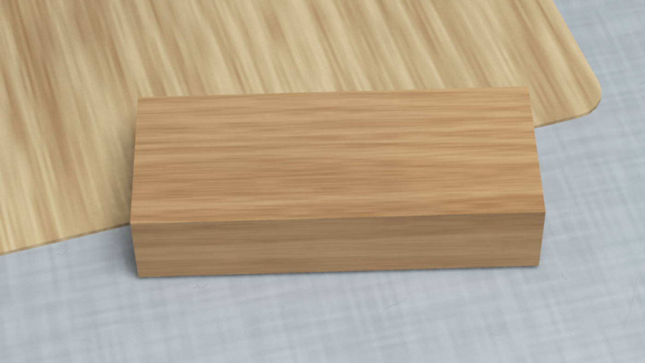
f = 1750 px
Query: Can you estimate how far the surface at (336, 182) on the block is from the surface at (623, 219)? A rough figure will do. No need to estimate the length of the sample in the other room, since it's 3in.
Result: The straight-line distance between the surface at (336, 182) on the block and the surface at (623, 219) is 4in.
